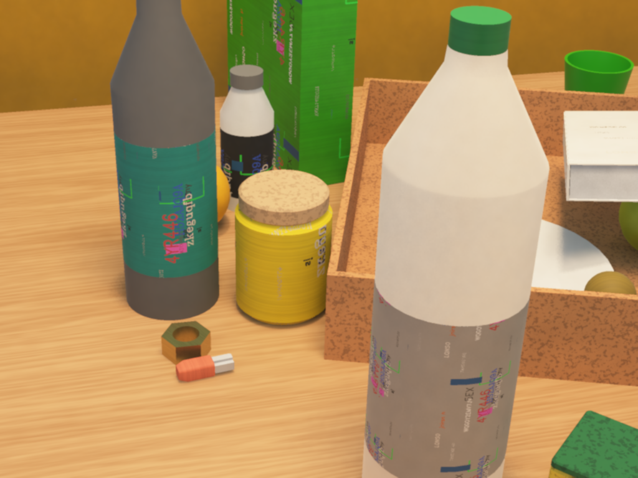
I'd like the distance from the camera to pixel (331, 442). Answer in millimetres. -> 700 mm
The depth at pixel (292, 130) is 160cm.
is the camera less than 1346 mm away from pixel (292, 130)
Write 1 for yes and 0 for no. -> 0
